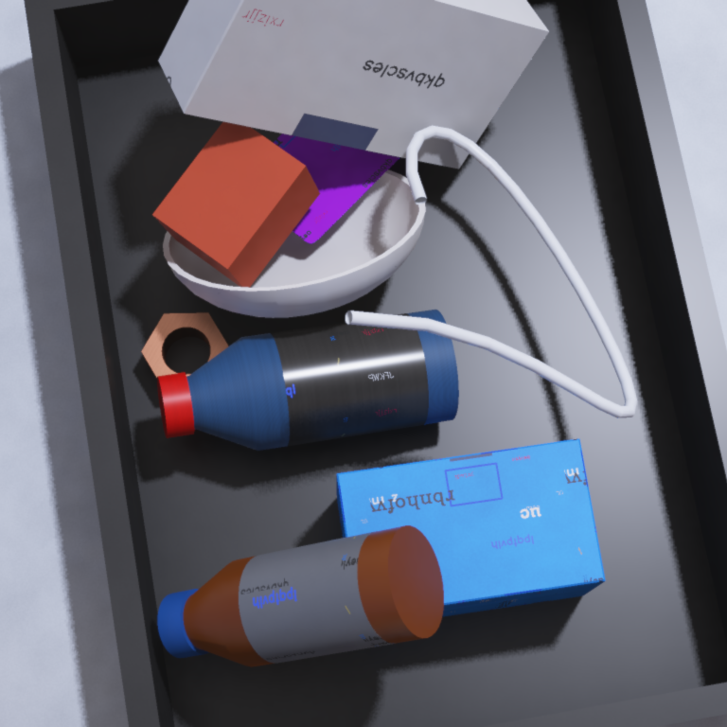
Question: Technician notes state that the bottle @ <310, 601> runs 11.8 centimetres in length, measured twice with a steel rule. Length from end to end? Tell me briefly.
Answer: 11.8 centimetres.

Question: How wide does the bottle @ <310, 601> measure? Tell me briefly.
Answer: 4.3 centimetres wide.

